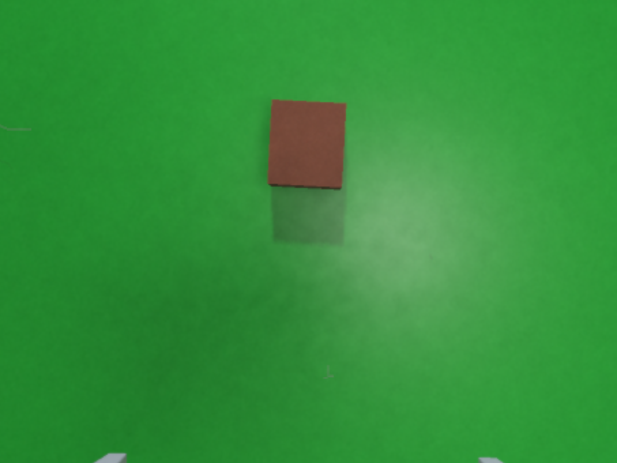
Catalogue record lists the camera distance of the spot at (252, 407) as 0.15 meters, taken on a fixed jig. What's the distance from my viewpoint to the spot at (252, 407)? It's 0.15 meters away.
